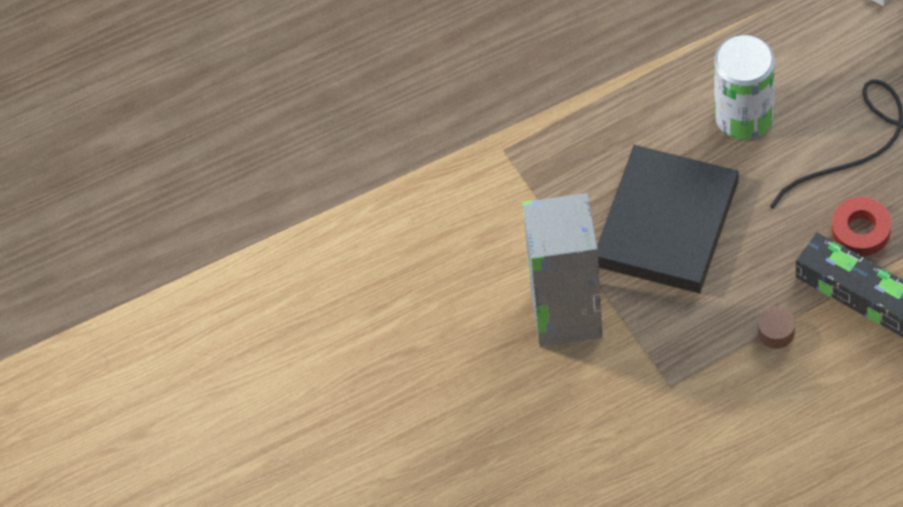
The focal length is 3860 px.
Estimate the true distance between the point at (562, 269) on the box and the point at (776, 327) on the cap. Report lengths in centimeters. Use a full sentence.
The distance from the point at (562, 269) on the box to the point at (776, 327) on the cap is 26 centimeters.
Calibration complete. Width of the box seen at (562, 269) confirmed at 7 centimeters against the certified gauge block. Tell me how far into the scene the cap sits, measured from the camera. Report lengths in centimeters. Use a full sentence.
The cap sits 405 centimeters from the camera.
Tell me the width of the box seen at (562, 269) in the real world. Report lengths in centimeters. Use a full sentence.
In reality, the box seen at (562, 269) is 7 centimeters wide.
